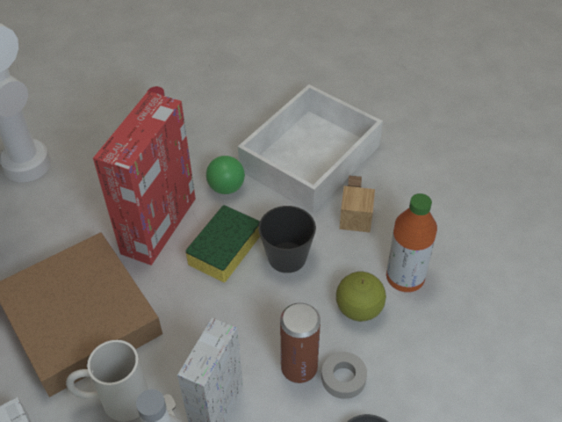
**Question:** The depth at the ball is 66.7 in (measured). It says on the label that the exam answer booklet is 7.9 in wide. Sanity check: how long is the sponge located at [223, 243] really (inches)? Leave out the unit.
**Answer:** 6.2

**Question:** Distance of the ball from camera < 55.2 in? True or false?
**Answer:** False

